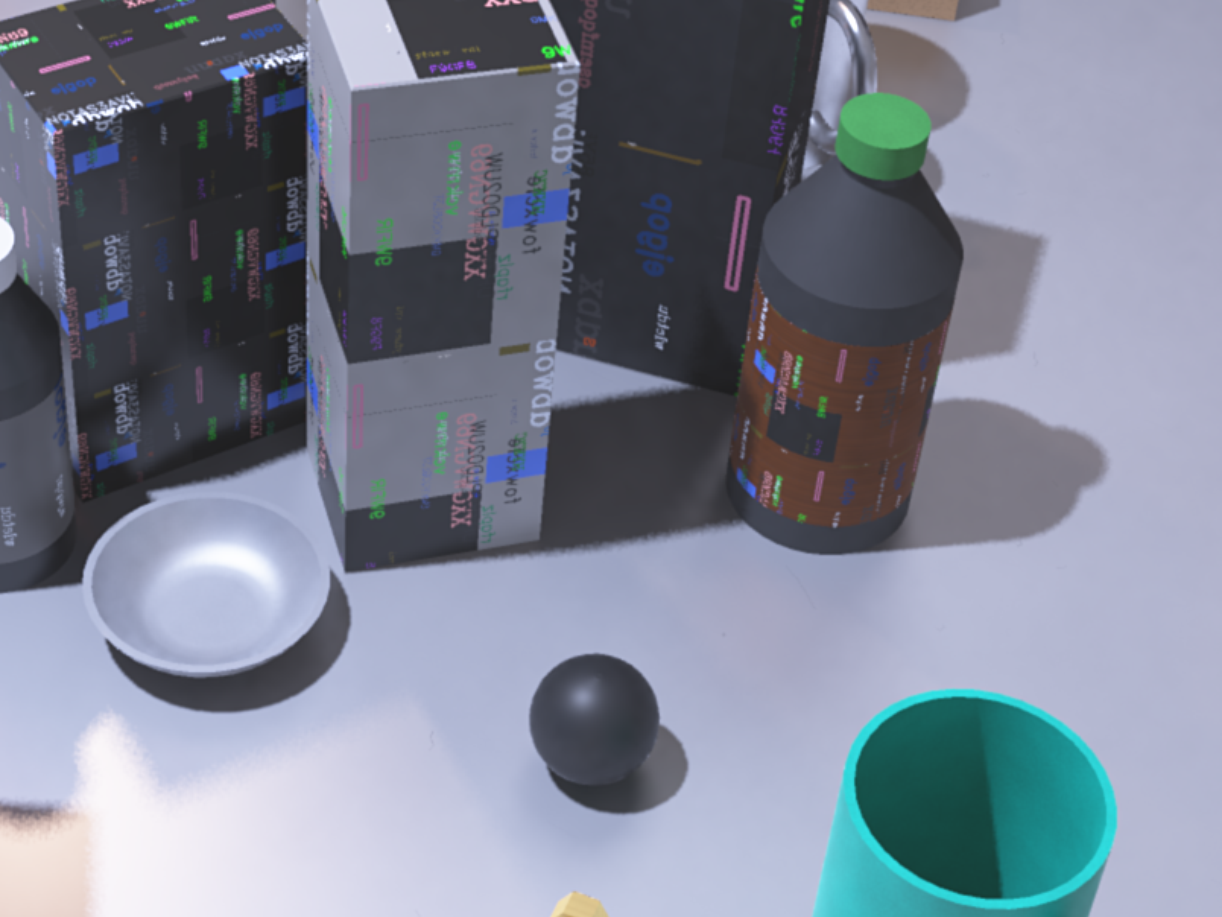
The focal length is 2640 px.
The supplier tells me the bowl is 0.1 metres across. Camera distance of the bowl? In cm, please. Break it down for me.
Physical size = 10.0 cm, as given
Endpoints: (82, 583), (329, 583)
Size in pixels = 329 − 82 = 247 px
Distance from the camera = focal length × physical size / size in pixels = 2640 × 10.0 / 247 = 106.9 cm
